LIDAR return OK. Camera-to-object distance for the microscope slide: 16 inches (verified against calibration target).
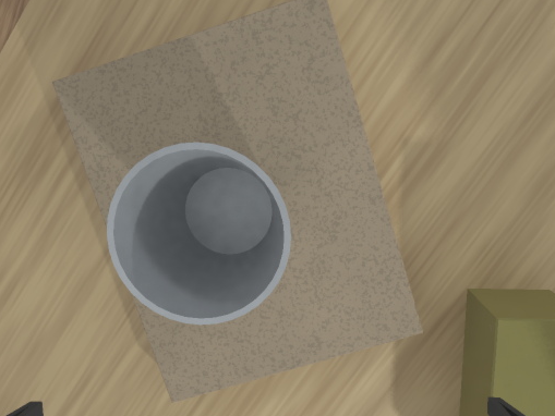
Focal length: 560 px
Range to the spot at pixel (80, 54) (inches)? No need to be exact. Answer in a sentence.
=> Its depth is about 14 inches.
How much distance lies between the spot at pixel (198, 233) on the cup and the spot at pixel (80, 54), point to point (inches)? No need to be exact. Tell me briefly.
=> ~5 inches
